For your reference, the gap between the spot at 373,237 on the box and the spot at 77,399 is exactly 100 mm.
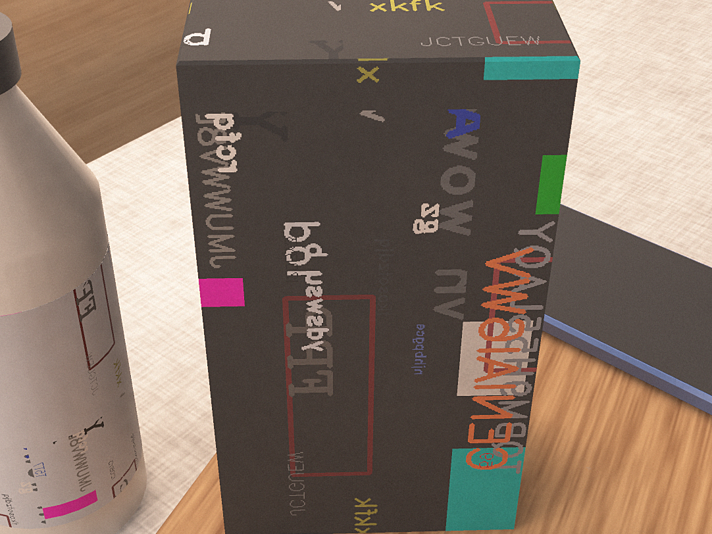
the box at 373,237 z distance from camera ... 268 mm
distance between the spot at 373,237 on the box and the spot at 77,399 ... 100 mm
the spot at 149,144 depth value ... 535 mm
